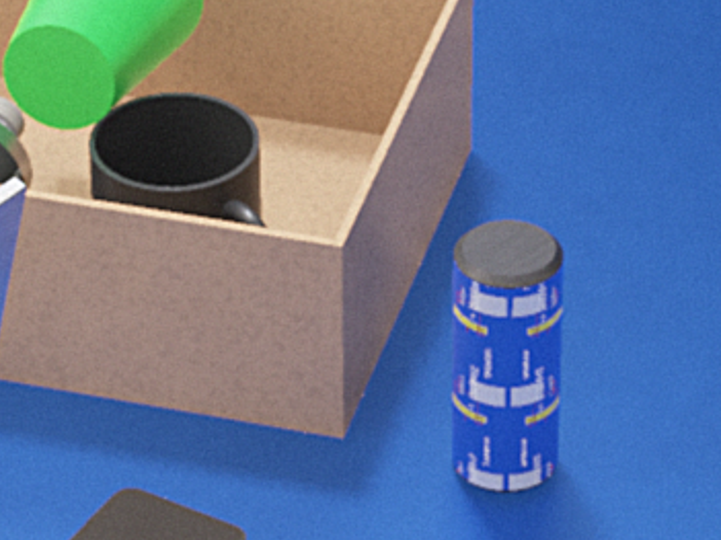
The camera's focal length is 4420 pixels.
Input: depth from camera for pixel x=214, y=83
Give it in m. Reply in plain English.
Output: It's about 2.43 m away.
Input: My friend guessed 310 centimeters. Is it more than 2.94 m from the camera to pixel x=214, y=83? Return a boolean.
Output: False
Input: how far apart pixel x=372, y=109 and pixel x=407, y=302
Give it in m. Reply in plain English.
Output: They're about 0.15 m apart.
